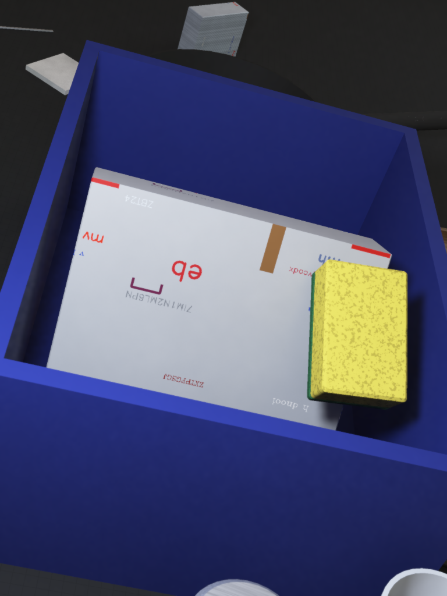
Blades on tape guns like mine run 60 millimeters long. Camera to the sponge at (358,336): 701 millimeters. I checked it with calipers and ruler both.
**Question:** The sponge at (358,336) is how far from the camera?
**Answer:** 701 millimeters

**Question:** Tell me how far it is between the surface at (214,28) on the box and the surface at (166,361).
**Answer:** 751 millimeters

